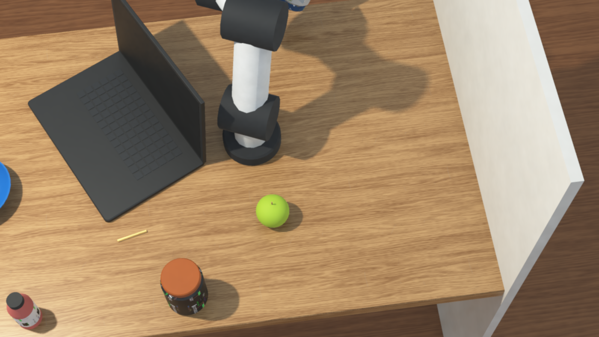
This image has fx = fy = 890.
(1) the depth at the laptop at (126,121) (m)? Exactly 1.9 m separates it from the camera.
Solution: 1.9 m
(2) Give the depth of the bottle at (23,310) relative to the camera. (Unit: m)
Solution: 1.64 m
